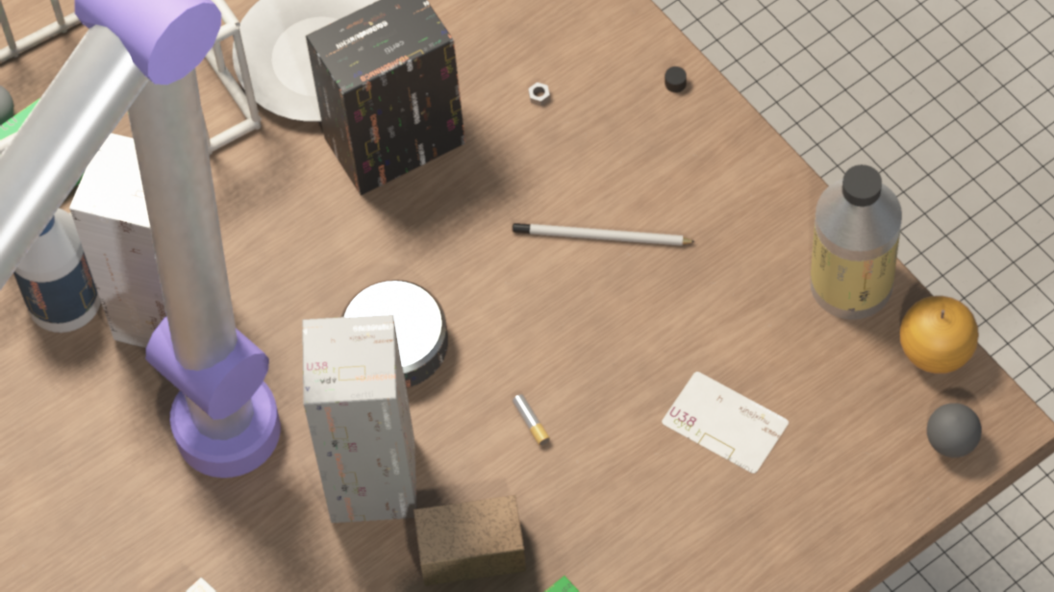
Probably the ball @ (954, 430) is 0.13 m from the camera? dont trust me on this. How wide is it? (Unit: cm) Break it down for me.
Distance ~ 237.2 cm
Edge pixels: (926, 430), (981, 430)
Span in pixels = 981 - 926 = 55 px
Focal length ~ 3070 px
Physical span = distance * span in pixels / focal length = 237.2 * 55 / 3070 = 4.2 cm
